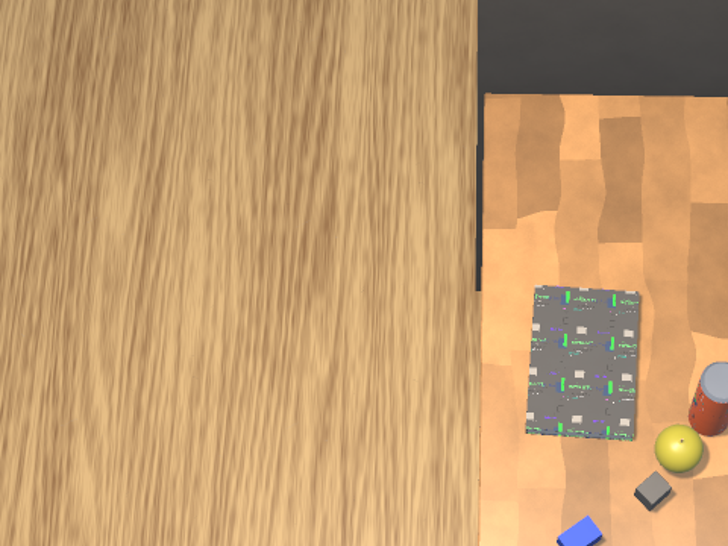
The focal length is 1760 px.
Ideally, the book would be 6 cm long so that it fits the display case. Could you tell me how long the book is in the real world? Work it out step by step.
Distance from the camera ≈ 222.8 cm
Edges: (579, 436), (588, 289)
Span in the image = √((588 − 579)² + (436 − 289)²) = 147 px
Real span = distance from the camera × span in the image / focal length = 222.8 × 147 / 1760 = 18.6 cm
